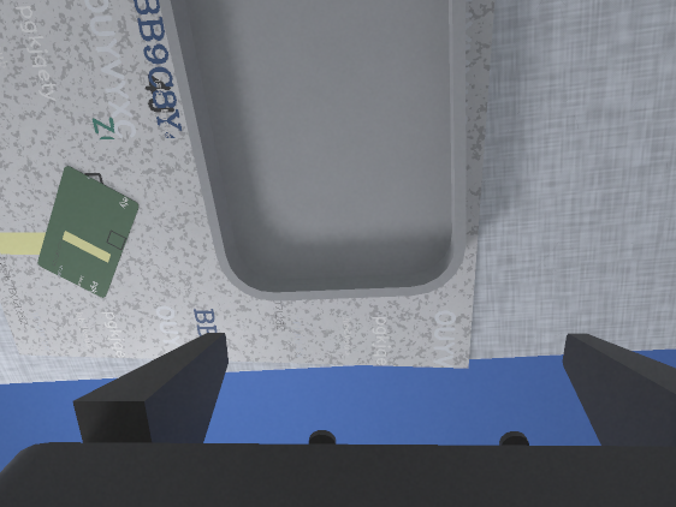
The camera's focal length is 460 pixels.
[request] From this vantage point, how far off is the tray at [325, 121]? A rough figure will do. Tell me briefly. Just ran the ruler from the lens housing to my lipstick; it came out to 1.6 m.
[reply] Somewhere near 0.28 m.
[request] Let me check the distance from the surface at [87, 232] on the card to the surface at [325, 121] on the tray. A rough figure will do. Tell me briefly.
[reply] Close to 0.19 m.
